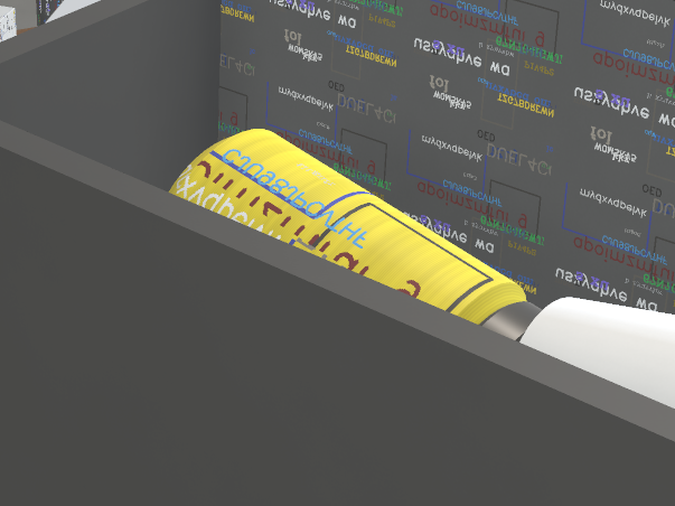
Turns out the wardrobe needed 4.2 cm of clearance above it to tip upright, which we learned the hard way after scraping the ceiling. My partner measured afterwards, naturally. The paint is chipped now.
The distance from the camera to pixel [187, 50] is 78.7 cm.
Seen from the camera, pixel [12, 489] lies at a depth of 72.7 cm.
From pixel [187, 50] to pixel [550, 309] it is 20.9 cm.
